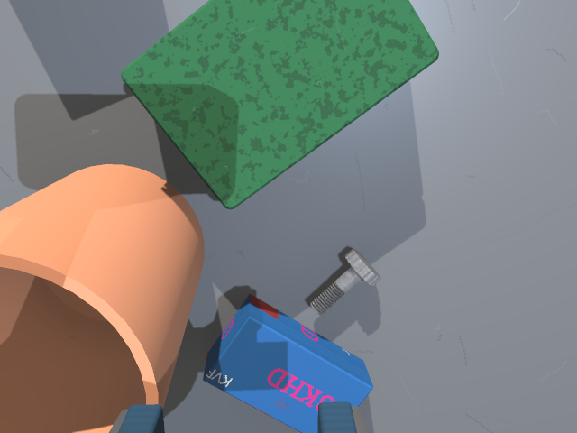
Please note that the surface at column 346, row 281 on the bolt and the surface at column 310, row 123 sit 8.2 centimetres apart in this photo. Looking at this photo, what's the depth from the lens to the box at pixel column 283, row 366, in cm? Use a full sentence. The box at pixel column 283, row 366 sits 22.3 centimetres from the camera.
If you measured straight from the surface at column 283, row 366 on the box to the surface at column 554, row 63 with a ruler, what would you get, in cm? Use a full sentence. The Euclidean distance from the surface at column 283, row 366 on the box to the surface at column 554, row 63 measures 18.3 centimetres.
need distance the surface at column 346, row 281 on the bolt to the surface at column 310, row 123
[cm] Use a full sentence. From the surface at column 346, row 281 on the bolt to the surface at column 310, row 123 it is 8.2 centimetres.
